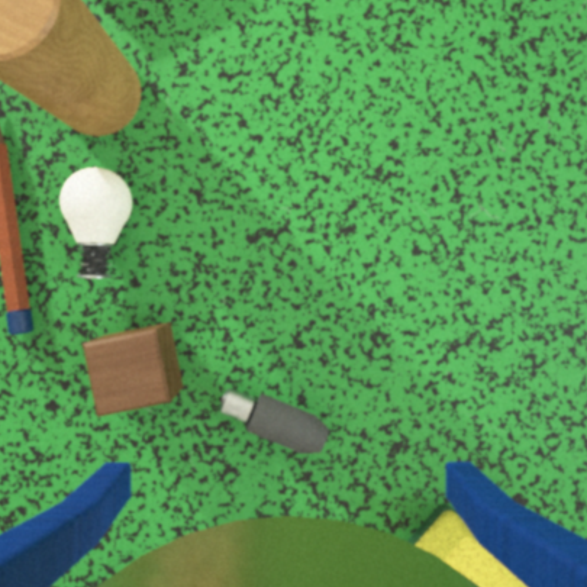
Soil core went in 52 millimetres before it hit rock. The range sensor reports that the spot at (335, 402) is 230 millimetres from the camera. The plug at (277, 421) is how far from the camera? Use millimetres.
214

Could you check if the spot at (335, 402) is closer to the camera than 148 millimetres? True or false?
False.

